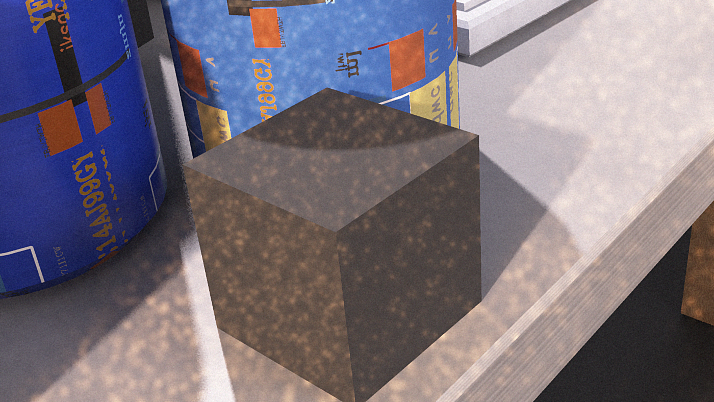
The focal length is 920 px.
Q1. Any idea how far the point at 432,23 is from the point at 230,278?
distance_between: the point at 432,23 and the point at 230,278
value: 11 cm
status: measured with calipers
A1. 11 cm

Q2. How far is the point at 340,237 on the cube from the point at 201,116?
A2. 12 cm

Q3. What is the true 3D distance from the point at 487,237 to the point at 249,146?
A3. 9.4 cm

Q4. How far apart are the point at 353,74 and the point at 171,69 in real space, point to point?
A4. 18.3 cm

